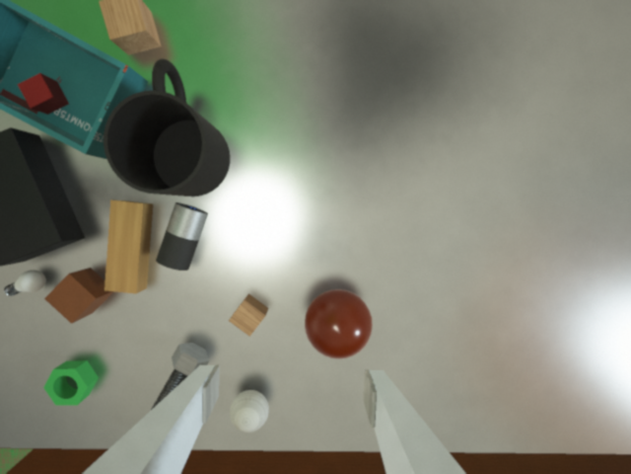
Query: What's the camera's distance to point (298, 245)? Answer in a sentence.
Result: The depth of point (298, 245) is 38.5 centimetres.
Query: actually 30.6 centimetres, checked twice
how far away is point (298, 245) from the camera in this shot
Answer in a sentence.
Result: The depth of point (298, 245) is 30.6 centimetres.
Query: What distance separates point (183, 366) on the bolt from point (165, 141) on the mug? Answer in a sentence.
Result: In the real scene, point (183, 366) on the bolt and point (165, 141) on the mug are separated by 18 centimetres, point to point.
